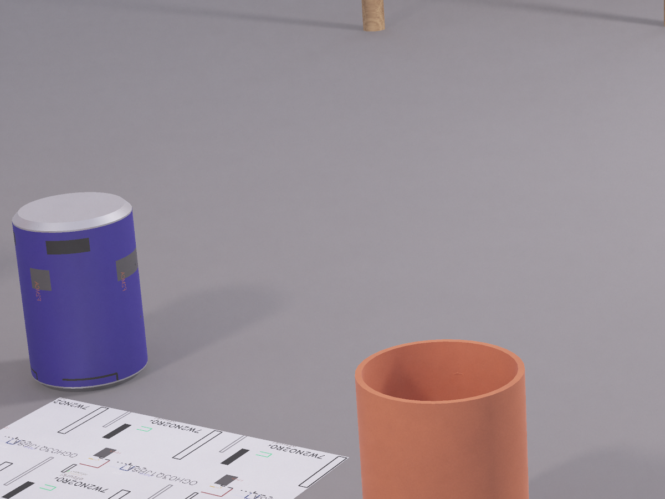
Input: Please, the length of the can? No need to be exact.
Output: 5 in
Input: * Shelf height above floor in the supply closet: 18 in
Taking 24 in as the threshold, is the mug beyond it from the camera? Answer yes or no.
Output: yes
